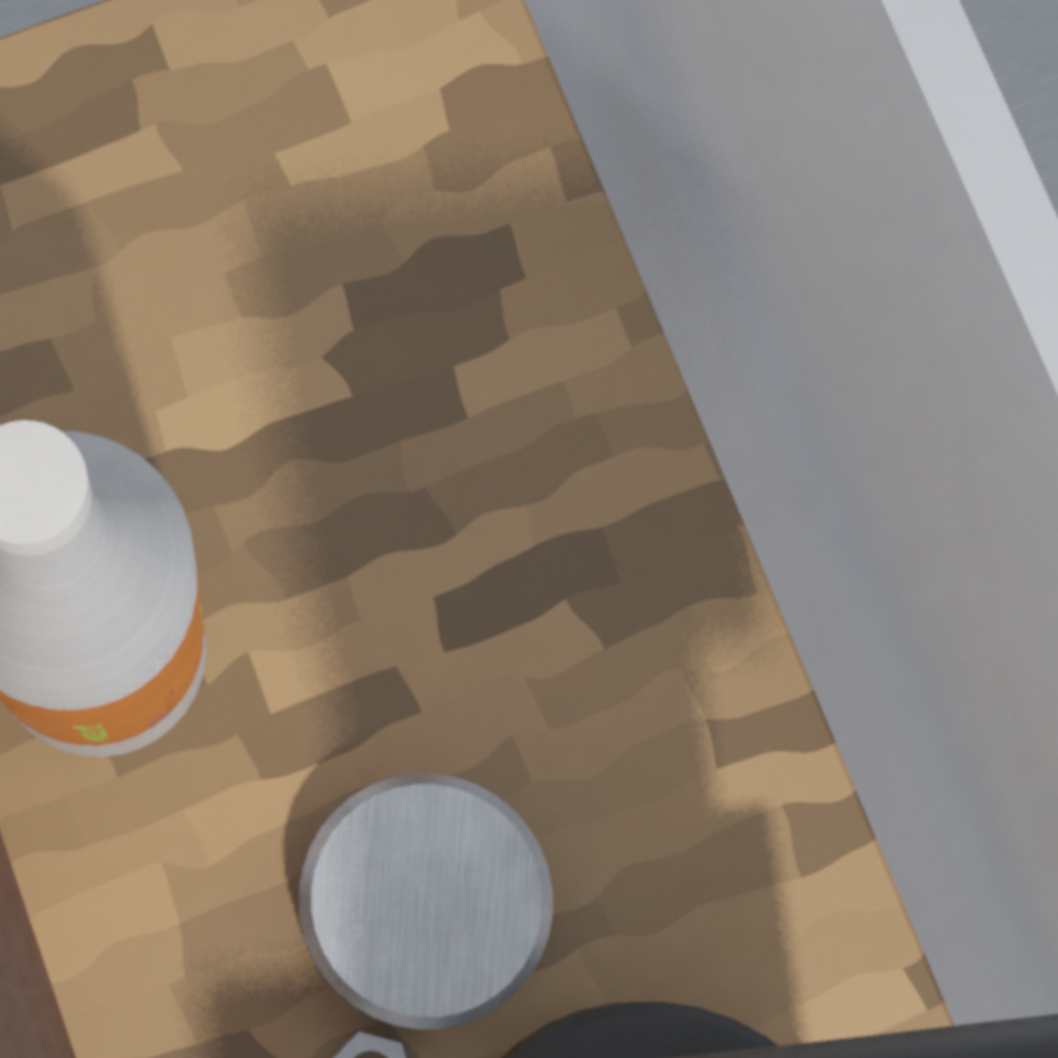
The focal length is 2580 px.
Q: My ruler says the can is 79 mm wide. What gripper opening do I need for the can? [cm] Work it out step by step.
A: Physical size = 7.9 cm (from the question)
So the width is 7.9 cm.
